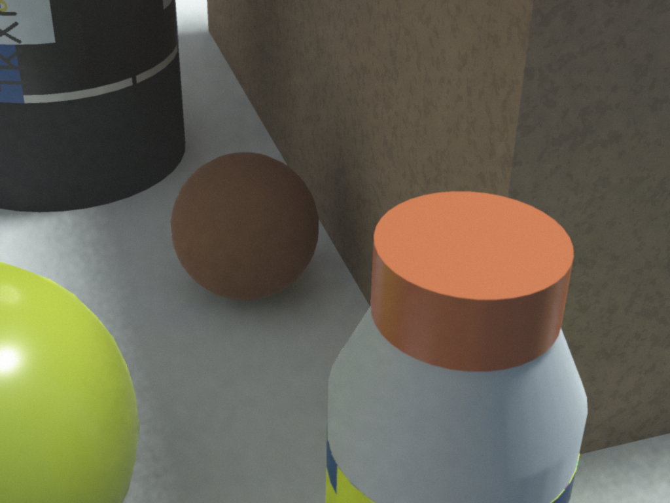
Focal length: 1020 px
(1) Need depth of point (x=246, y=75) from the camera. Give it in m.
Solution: 0.413 meters
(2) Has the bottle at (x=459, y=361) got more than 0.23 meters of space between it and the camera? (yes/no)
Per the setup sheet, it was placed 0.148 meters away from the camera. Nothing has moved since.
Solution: no
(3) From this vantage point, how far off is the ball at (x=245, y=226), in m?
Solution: 0.274 meters
